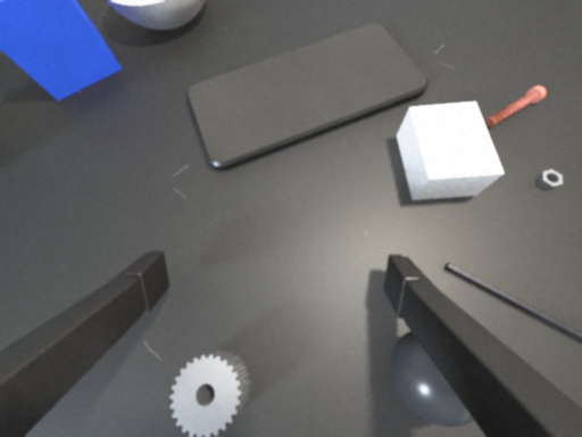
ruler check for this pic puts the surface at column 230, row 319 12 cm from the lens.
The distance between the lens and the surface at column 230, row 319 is 12 cm.
